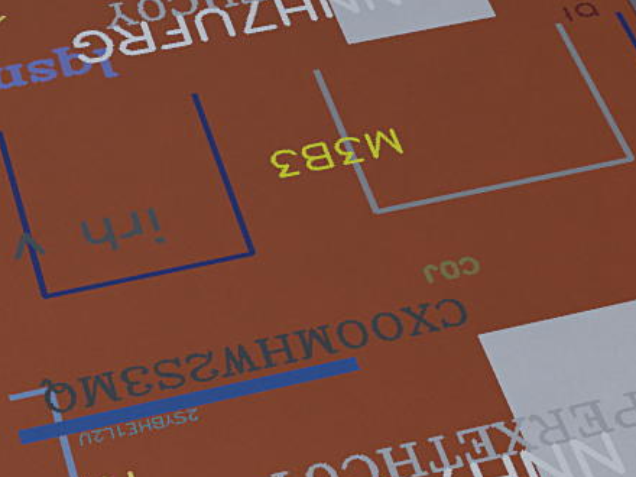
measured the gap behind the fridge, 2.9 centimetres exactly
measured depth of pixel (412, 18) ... 38.3 centimetres.
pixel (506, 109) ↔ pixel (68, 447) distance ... 9.3 centimetres.
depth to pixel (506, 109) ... 36.7 centimetres.
